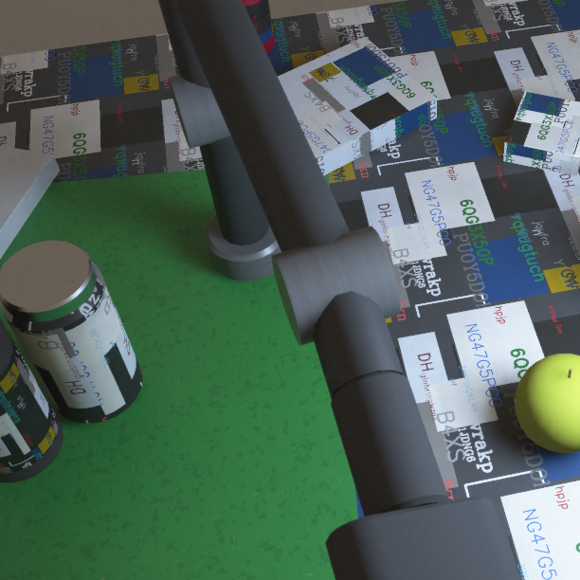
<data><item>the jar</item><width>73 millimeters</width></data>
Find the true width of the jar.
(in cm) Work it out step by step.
Actual size = 7.3 cm (your figure)
There's nothing to calculate: the width is 7.3 cm.
